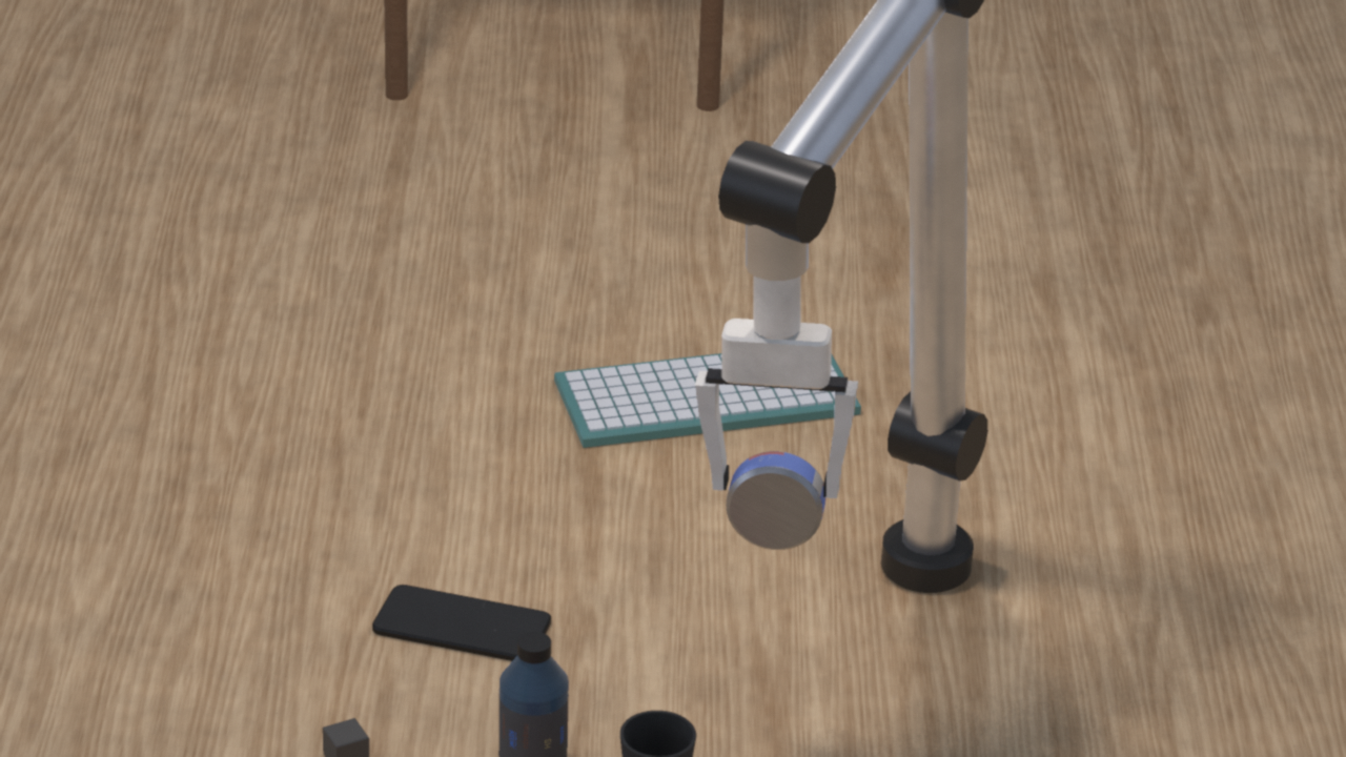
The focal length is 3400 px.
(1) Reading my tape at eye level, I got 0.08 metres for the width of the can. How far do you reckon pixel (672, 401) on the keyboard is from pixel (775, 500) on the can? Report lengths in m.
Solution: 0.6 metres.
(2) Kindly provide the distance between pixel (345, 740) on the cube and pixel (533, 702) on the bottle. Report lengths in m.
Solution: 0.18 metres.
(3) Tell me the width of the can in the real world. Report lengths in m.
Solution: 0.08 metres.
